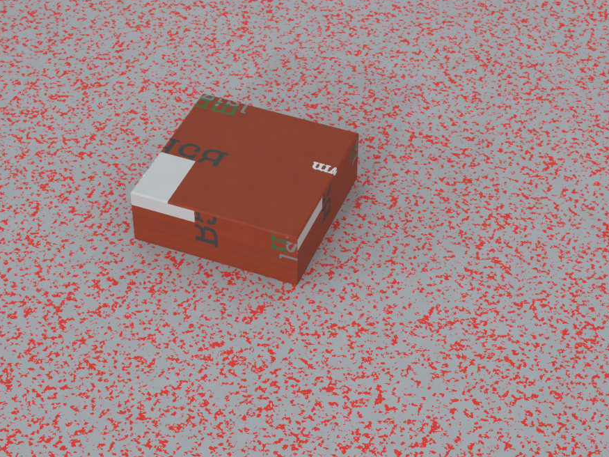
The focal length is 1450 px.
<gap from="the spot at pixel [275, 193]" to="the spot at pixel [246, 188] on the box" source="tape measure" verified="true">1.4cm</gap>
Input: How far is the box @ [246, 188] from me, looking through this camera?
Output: 69cm from the camera.
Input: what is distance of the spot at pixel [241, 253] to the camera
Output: Depth: 68.7cm.
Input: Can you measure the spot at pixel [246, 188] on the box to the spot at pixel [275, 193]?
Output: It comes to 1.4cm.
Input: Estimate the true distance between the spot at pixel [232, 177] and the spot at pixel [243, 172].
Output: I get 0.6cm.
